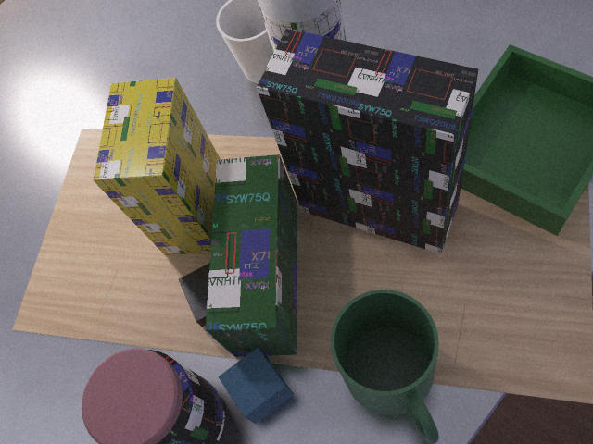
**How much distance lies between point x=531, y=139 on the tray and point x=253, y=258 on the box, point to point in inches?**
approx. 12.5 inches

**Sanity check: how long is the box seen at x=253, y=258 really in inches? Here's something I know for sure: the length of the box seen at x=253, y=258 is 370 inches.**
Roughly 6.9 inches. The 370 inches figure must have the wrong number or unit.

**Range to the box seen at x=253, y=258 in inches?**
approx. 20.7 inches

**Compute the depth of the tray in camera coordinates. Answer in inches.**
approx. 25 inches

